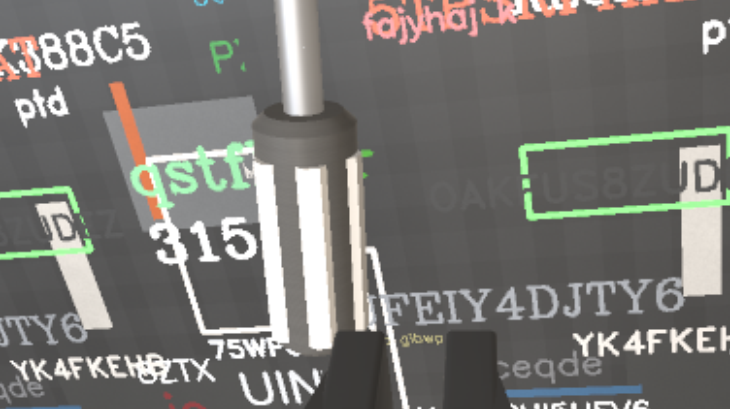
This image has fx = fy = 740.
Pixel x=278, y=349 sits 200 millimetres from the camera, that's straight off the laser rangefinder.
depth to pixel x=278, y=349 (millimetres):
200
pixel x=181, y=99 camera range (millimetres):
177
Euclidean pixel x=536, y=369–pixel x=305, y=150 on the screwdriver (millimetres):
84
